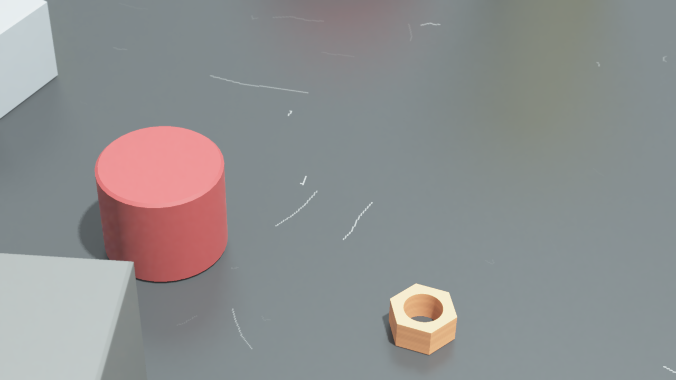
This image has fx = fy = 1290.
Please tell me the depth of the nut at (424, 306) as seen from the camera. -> roughly 34.7 cm
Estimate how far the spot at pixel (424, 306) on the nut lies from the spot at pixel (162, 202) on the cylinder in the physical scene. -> roughly 7.5 cm
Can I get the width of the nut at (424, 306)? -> roughly 1.8 cm
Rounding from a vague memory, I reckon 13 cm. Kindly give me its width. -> roughly 1.8 cm
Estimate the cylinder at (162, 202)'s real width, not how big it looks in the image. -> roughly 3.4 cm
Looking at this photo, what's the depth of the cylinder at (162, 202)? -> roughly 34 cm
